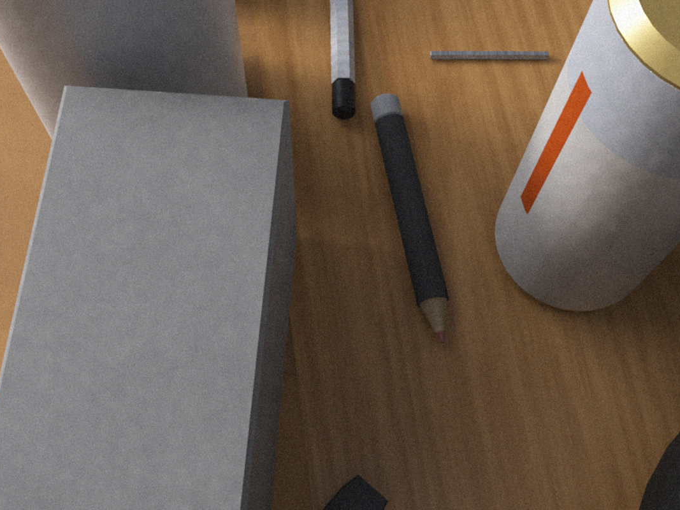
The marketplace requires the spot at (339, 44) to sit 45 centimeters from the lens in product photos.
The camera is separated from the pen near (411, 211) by 29 centimeters.
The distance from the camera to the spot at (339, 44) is 32 centimeters.
